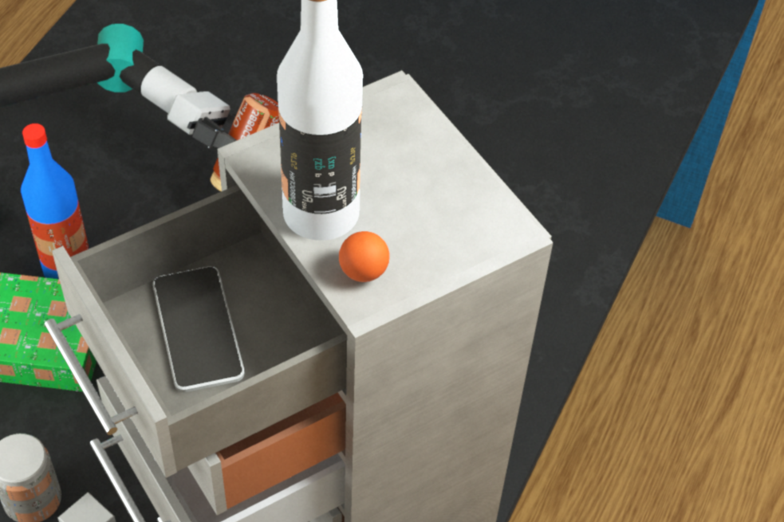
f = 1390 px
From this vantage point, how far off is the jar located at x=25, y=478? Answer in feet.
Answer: 5.9 feet
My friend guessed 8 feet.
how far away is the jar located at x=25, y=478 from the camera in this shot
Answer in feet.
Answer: 5.9 feet
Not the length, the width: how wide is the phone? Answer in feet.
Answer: 0.2 feet
